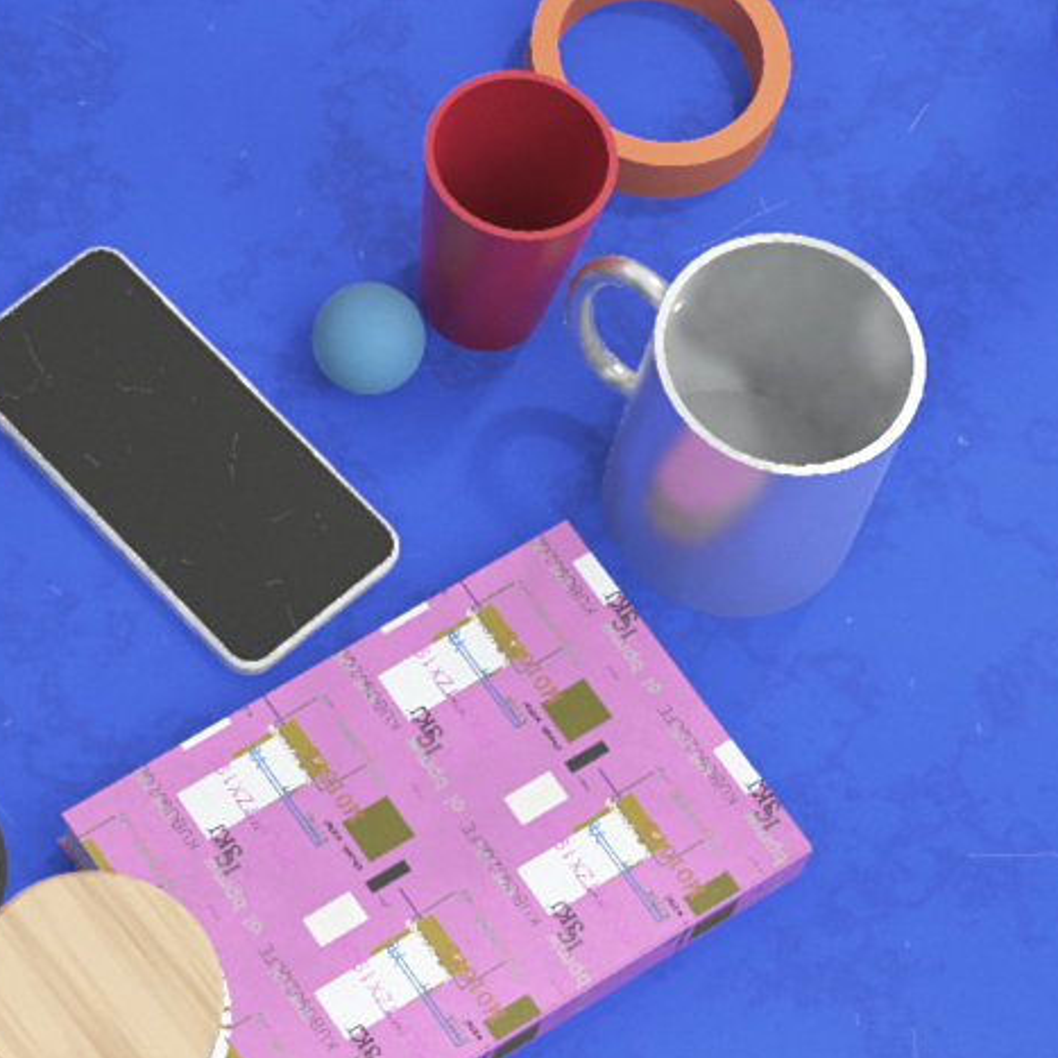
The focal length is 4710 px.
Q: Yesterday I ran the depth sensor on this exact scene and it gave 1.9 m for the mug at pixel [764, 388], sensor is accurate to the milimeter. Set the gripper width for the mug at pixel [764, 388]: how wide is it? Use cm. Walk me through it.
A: Depth = 190.0 cm (given)
Edges: (612, 445), (917, 403)
Size in the image = √((917 − 612)² + (445 − 403)²) = 308 px
Real size = depth × size in the image / focal length = 190.0 × 308 / 4710 = 12.4 cm
